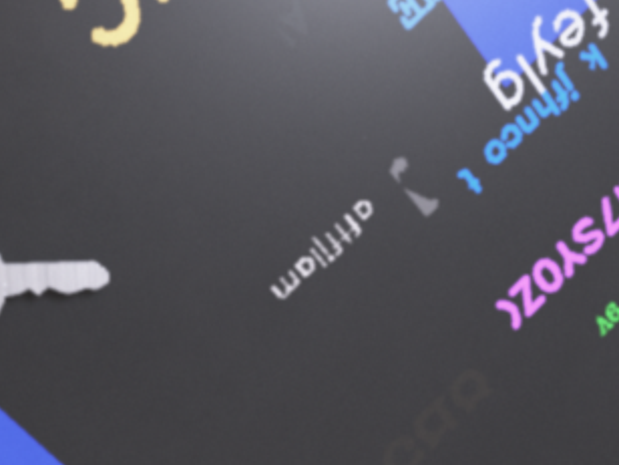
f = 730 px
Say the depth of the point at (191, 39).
17.4 centimetres
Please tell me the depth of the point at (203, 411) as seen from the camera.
18 centimetres
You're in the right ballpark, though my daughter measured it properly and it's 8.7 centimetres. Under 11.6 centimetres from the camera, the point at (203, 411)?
yes
